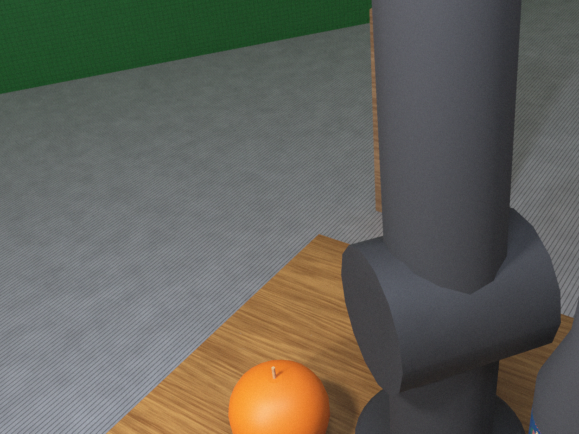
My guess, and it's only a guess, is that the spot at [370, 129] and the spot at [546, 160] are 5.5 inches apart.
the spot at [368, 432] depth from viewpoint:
20.6 inches
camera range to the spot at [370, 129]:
94.6 inches
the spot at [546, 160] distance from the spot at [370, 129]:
22.6 inches
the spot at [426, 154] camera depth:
14.1 inches
